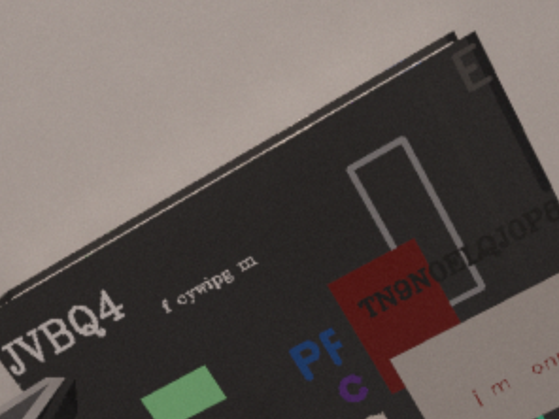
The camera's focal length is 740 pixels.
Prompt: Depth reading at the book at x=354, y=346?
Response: About 16.7 centimetres from the camera.

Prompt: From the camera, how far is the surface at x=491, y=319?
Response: 16.5 centimetres or so.

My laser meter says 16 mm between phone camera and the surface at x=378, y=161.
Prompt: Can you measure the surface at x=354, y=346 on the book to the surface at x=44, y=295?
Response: That's roughly 7.1 centimetres.

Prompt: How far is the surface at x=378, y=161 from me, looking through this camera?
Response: That 16 mm doesn't fit this picture. I'd estimate 15.7 centimetres.

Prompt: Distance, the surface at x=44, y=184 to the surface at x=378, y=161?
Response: About 8.2 centimetres, straight-line.

